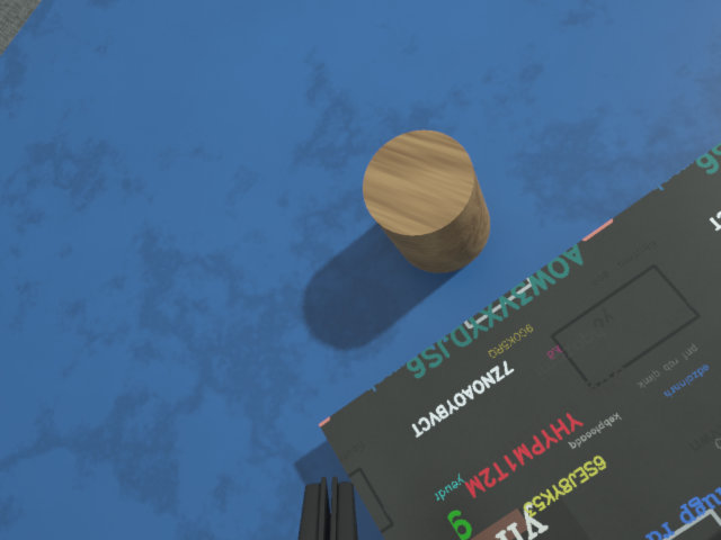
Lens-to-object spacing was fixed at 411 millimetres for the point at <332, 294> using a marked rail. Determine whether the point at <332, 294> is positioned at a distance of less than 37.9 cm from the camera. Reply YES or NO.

NO

